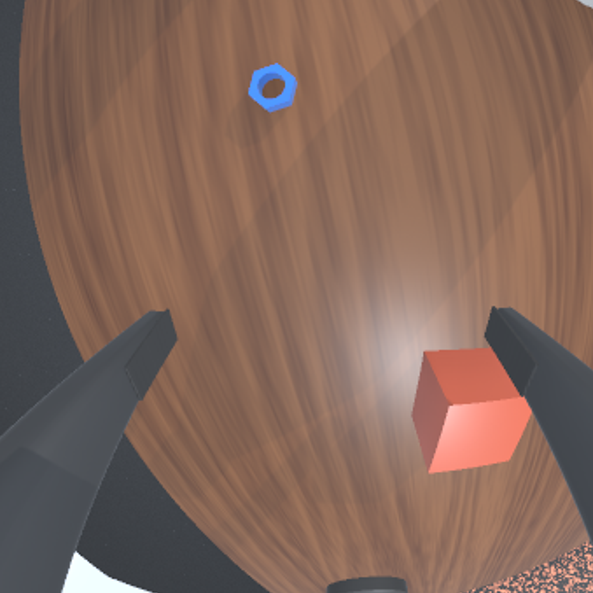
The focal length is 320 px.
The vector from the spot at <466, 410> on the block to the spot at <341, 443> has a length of 8.3 cm.
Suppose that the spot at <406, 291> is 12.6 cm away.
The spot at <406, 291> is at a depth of 12.6 cm.
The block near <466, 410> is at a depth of 10 cm.
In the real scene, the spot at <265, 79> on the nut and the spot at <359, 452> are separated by 18.2 cm, point to point.
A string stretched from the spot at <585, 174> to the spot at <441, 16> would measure 9.5 cm.
